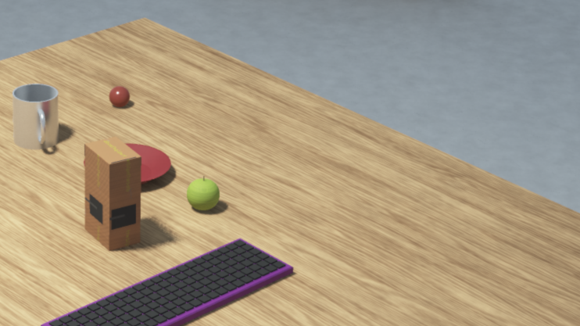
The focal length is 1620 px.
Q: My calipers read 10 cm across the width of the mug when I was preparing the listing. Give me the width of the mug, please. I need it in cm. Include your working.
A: True size ≈ 10.0 cm (your figure)
No estimate is needed, so the answer is 10.0 cm.
